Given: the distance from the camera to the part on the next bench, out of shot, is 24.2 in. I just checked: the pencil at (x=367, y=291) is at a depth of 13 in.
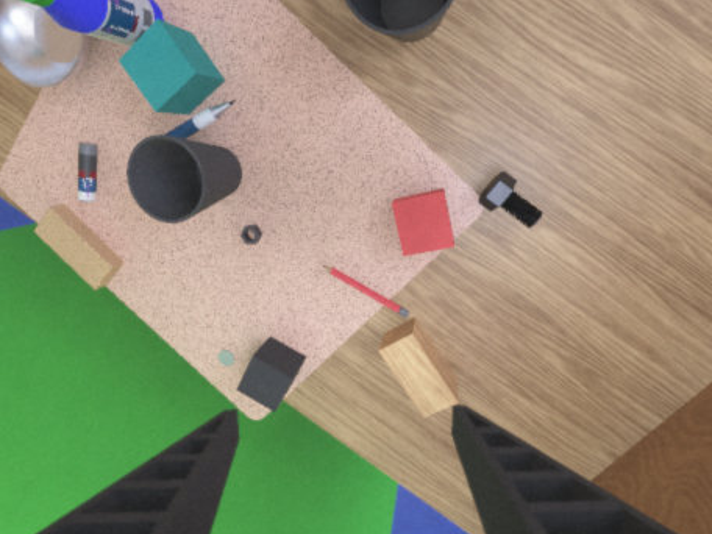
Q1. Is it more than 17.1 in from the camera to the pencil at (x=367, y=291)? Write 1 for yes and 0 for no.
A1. 0

